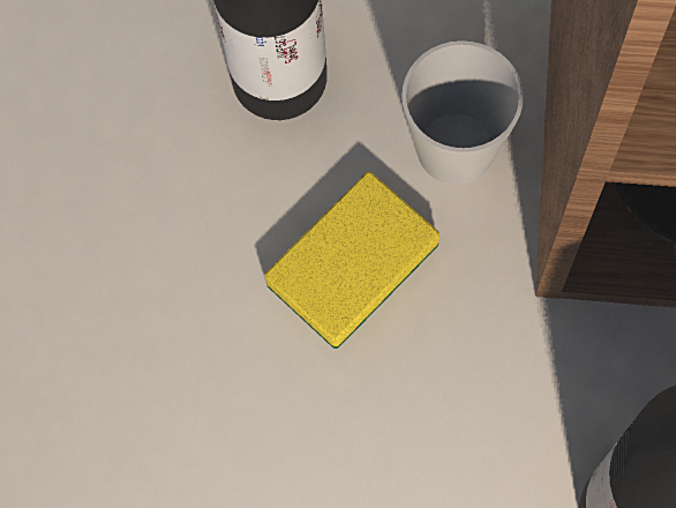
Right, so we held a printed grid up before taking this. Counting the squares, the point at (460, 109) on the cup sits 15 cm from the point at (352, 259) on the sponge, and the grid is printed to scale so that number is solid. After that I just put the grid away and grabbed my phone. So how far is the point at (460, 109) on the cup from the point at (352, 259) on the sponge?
15 cm

